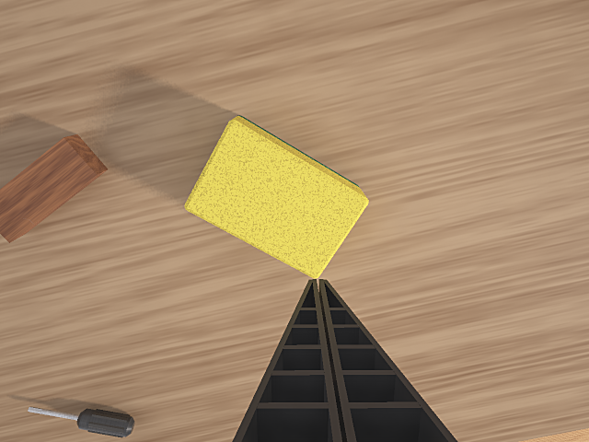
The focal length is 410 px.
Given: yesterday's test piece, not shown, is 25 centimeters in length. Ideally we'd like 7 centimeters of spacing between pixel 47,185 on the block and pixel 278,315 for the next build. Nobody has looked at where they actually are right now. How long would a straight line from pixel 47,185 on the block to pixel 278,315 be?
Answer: My estimate is 17.6 centimeters.
